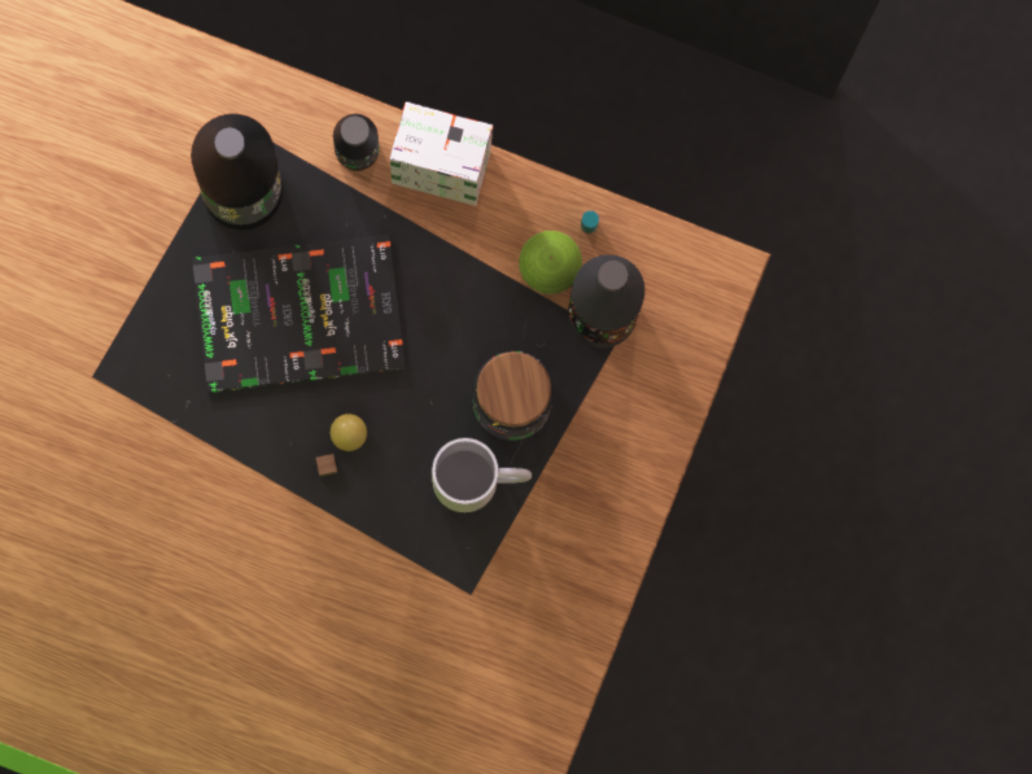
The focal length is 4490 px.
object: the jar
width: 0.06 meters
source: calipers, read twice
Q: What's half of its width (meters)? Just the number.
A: 0.03
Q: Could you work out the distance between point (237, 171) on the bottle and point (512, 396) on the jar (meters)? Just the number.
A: 0.28
